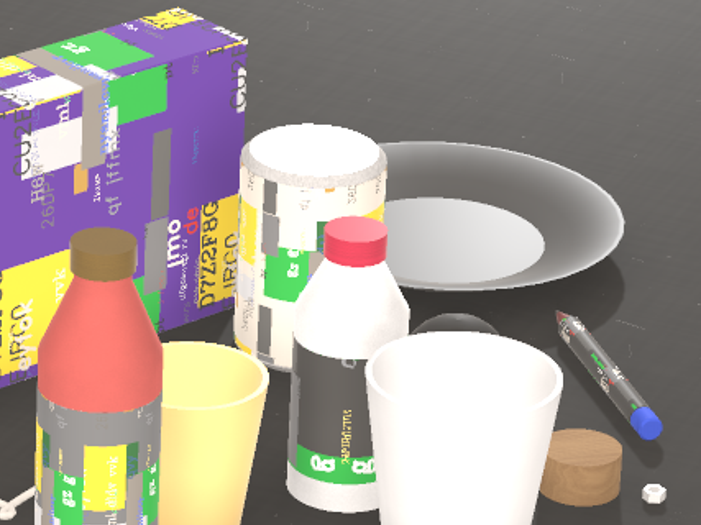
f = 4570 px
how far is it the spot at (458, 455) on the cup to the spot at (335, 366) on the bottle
0.1 m.
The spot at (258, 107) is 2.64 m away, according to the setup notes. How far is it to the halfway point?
1.32 m.
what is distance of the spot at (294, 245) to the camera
2.29 m.
